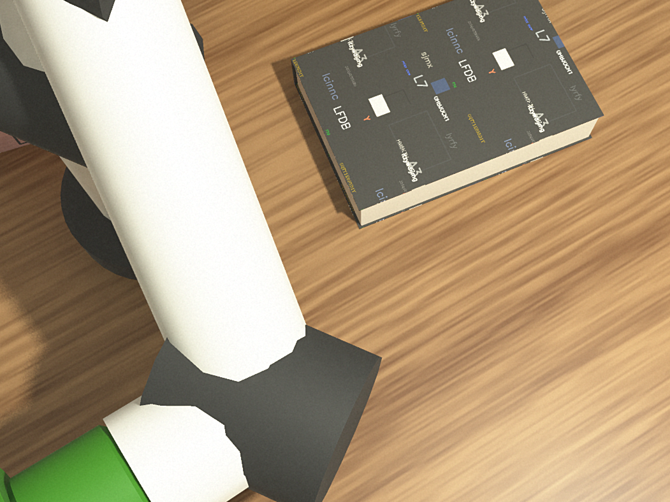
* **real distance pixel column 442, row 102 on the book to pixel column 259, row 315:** 25.1 centimetres
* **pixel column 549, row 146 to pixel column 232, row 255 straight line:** 29.2 centimetres
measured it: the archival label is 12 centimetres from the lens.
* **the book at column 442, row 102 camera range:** 58.7 centimetres
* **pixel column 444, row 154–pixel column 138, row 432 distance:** 27.8 centimetres
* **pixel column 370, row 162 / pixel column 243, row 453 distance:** 23.6 centimetres
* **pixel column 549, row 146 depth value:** 59.8 centimetres
